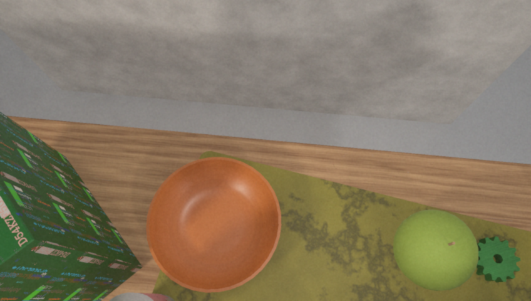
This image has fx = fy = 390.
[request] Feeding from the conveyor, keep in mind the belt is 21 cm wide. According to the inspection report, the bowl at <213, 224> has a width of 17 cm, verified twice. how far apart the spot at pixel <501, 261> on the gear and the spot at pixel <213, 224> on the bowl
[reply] 37.1 cm.
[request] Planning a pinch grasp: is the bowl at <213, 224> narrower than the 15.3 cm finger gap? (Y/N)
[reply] N.
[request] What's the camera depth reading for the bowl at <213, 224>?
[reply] 53.1 cm.
